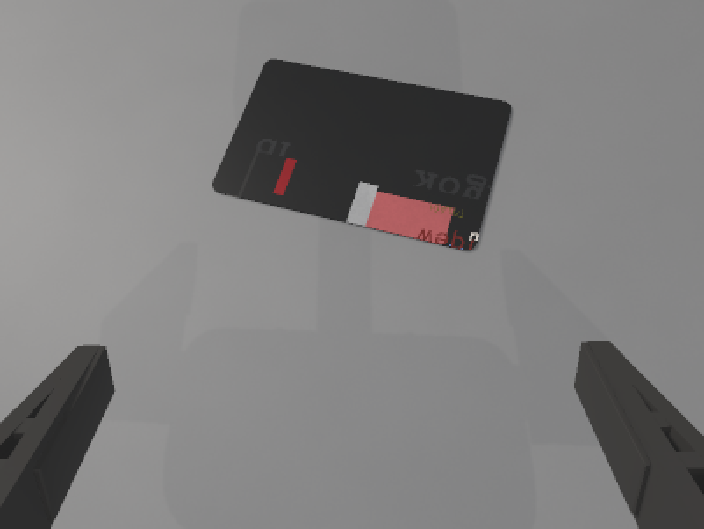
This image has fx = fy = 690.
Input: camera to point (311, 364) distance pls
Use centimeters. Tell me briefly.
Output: Its depth is about 19.6 cm.
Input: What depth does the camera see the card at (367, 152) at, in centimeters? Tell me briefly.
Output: Roughly 22 cm.
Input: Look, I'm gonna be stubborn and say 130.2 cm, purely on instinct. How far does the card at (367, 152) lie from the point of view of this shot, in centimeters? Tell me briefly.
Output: Maybe 22 cm.
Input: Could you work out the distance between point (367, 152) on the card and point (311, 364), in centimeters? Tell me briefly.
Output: Around 7 cm.
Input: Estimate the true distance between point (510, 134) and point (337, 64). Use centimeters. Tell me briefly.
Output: About 6.4 cm, straight-line.
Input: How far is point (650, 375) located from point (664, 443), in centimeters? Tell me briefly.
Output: 8.9 cm
